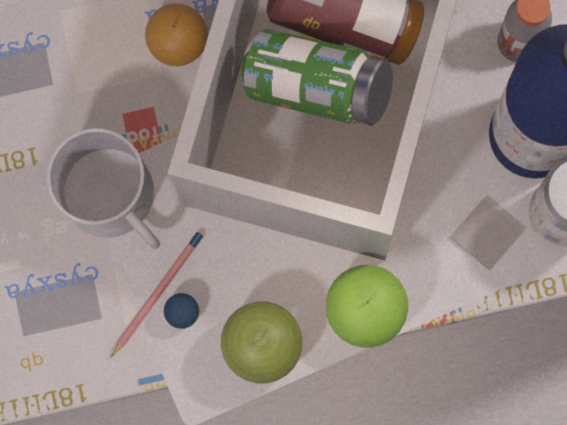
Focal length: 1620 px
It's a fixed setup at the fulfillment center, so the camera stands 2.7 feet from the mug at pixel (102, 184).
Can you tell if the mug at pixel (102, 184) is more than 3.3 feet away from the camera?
no
